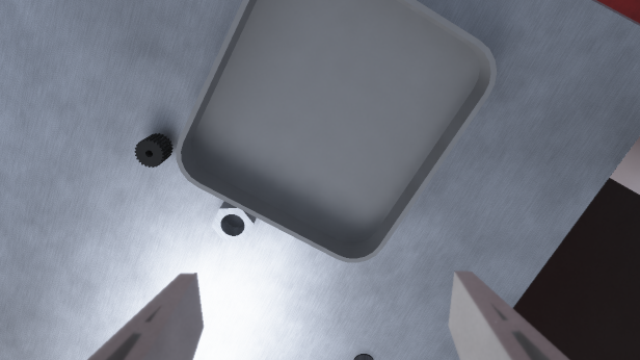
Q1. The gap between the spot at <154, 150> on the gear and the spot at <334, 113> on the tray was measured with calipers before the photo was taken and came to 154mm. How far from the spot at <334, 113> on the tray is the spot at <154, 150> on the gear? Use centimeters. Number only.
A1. 15.4

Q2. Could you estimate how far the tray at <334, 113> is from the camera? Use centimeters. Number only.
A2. 37.1

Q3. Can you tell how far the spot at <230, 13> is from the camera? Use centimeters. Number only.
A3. 35

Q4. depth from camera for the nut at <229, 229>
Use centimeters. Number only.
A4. 40.6

